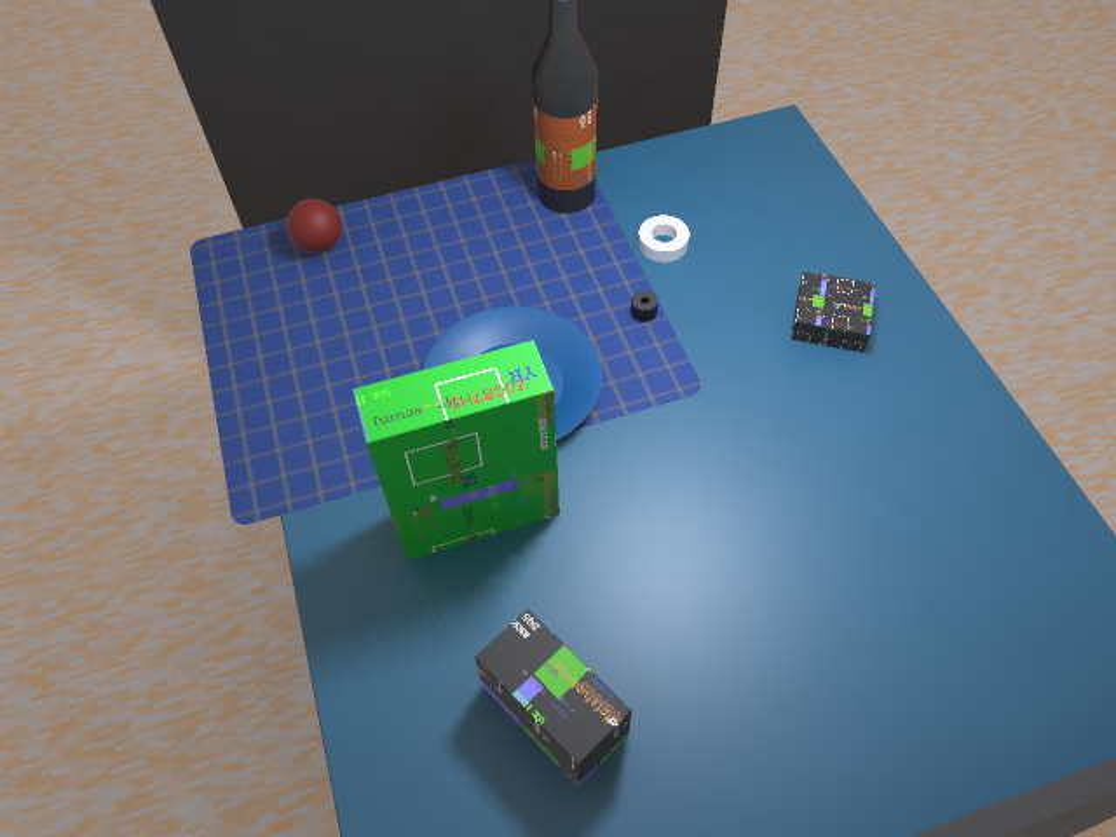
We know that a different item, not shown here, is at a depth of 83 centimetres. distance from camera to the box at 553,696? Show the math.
Actual size ~ 13.8 cm
Edge pixels: (495, 638), (610, 753)
Apparent size = sqrt((610 - 495)**2 + (753 - 638)**2) = 163 px
Focal length ~ 950 px
Depth = focal length * actual size / apparent size = 950 * 13.8 / 163 = 80.4 cm
